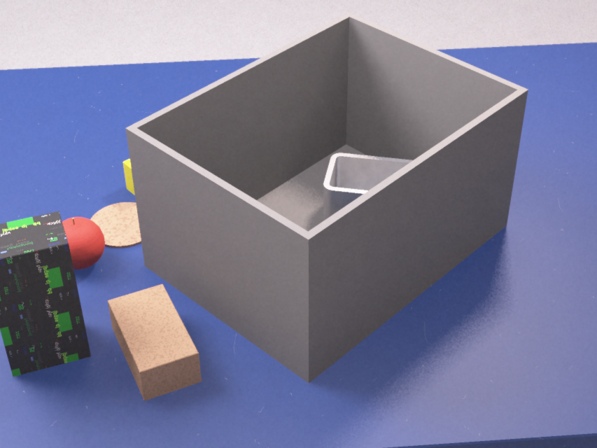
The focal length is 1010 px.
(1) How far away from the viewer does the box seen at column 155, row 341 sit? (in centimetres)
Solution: 117.1 centimeters.
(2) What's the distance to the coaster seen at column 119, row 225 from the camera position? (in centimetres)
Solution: 140.9 centimeters.
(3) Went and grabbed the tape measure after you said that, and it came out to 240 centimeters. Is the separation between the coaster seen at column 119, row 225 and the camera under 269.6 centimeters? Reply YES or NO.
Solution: YES.
